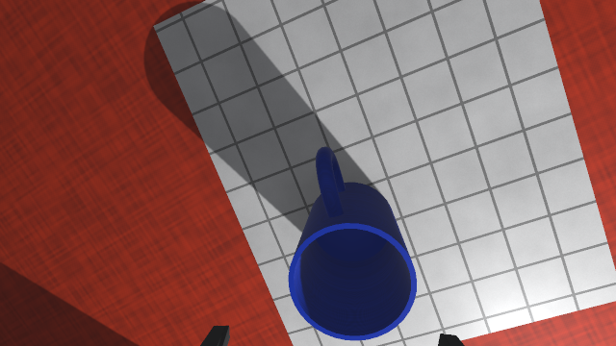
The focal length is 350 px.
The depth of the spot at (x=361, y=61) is 10.3 inches.
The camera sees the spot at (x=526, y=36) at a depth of 9.6 inches.
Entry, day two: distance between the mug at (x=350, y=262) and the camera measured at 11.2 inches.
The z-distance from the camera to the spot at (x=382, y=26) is 10 inches.
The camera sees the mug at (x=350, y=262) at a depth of 11.2 inches.
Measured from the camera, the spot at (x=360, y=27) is 10.1 inches away.
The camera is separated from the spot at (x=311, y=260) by 9.8 inches.
